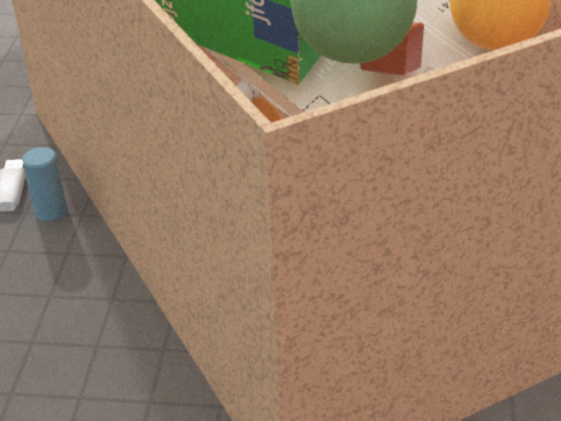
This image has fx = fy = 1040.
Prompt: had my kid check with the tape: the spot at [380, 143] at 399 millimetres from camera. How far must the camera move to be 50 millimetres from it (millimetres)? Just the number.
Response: 349

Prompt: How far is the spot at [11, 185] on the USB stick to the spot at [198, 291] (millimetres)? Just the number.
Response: 229

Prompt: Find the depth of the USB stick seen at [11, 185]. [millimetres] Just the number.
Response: 696

